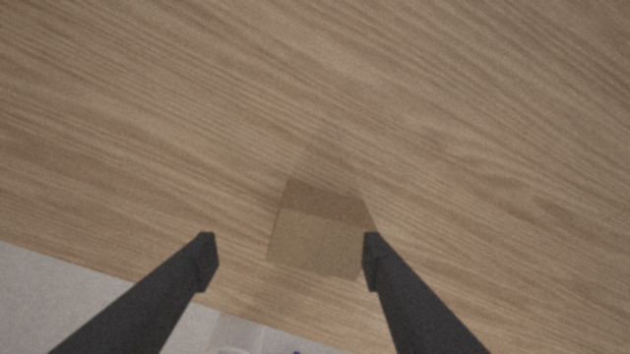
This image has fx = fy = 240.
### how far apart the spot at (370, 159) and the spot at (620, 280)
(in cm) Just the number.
44.3

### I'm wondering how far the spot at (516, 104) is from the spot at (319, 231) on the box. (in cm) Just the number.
25.7

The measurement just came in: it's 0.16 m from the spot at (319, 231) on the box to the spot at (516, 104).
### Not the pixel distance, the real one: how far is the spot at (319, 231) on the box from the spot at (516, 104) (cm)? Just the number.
16

